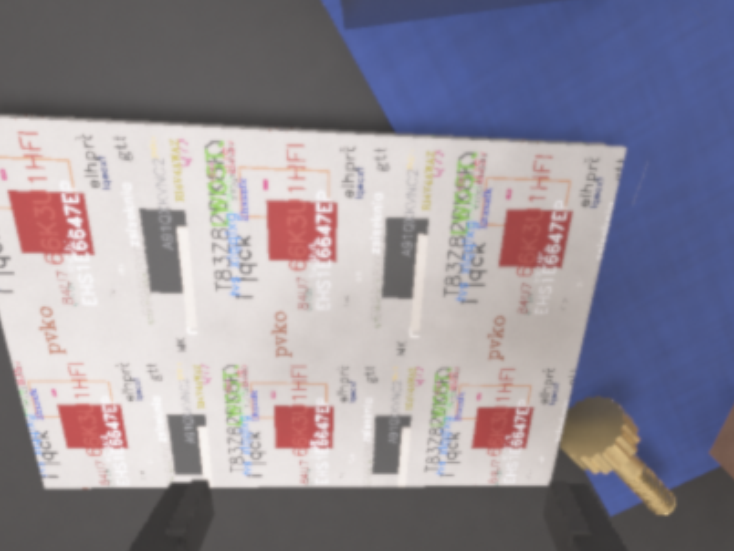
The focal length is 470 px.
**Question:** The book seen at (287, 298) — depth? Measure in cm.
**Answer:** About 16.3 cm

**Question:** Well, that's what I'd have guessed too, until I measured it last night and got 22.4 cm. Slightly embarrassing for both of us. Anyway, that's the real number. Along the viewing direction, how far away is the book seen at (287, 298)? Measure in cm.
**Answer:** 22.4 cm

